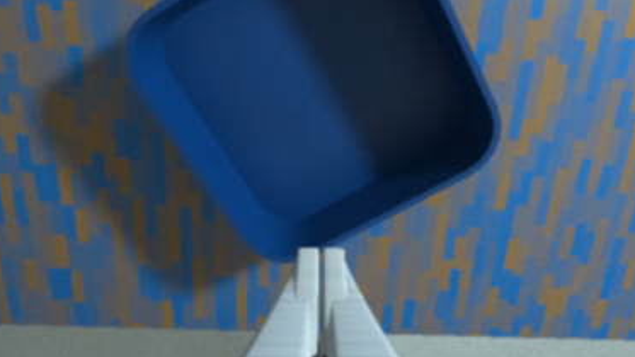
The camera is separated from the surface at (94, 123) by 39.6 cm.
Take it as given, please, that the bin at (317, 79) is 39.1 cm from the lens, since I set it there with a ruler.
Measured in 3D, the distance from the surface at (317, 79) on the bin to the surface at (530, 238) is 28.3 cm.
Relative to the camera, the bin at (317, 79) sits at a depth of 39.1 cm.
